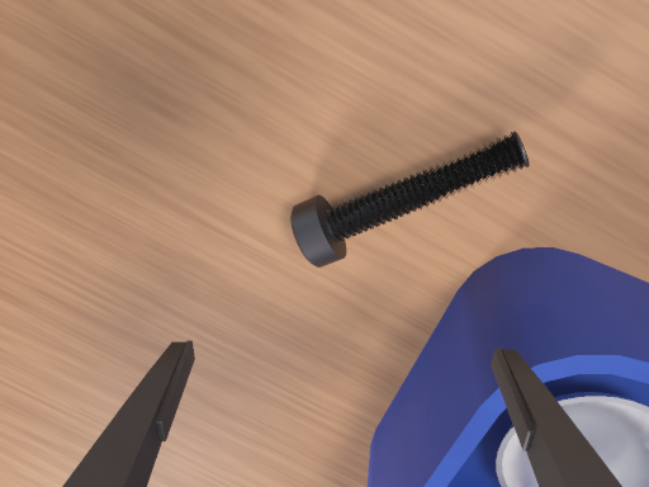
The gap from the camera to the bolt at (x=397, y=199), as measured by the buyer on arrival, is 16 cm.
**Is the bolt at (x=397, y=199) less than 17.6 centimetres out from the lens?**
Yes

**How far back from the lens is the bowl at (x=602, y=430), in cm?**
19.9

